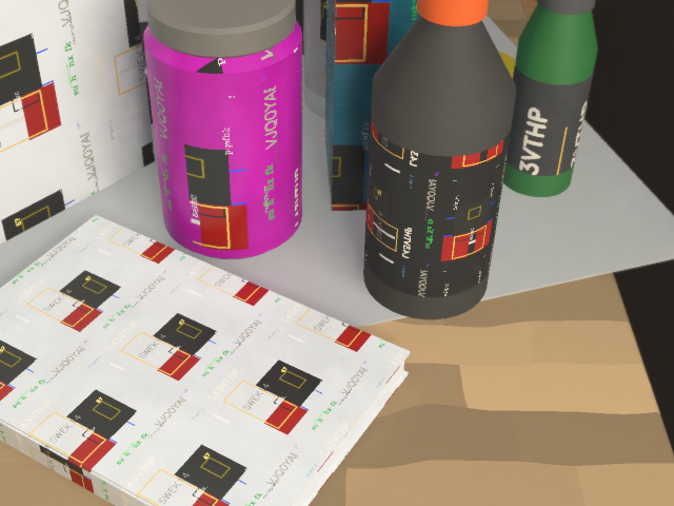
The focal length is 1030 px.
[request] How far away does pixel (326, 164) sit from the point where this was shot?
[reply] Estimated at 612 mm.
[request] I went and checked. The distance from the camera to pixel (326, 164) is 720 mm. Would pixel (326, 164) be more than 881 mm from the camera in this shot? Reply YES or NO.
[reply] NO
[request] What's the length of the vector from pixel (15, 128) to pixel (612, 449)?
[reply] Straight line: 385 mm.
